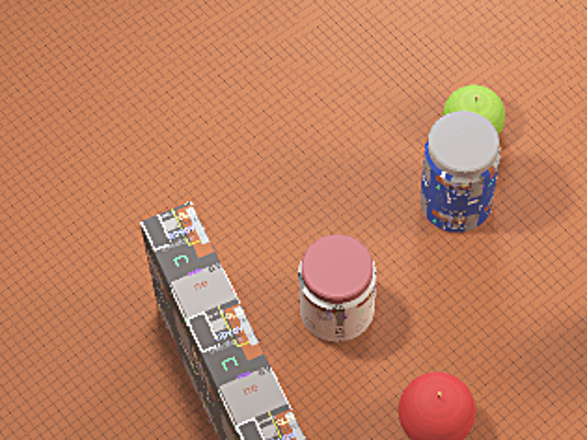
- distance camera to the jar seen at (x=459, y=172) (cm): 180
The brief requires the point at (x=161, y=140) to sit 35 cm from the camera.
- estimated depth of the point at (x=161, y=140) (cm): 197
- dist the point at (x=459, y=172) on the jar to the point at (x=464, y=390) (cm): 22
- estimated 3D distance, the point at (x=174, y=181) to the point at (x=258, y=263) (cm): 14
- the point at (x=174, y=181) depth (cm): 195
